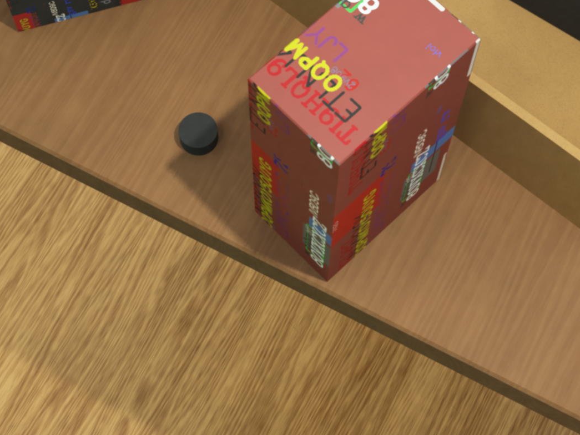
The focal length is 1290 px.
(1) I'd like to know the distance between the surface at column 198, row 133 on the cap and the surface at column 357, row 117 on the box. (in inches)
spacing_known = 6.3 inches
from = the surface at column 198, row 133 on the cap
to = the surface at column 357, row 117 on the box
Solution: 6.3 inches
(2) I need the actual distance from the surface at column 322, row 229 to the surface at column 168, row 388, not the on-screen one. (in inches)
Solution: 27.1 inches
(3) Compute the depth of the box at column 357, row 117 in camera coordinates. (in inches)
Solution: 19.4 inches
